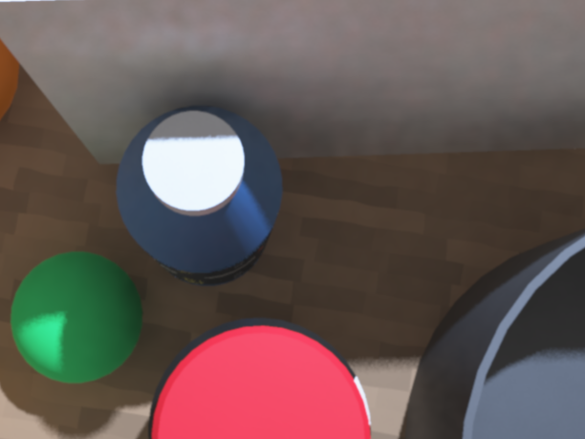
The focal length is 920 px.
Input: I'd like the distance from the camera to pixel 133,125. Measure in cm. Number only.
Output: 36
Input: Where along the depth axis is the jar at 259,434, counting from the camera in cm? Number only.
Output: 28
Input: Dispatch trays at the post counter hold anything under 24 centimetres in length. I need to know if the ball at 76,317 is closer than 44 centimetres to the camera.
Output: Yes.
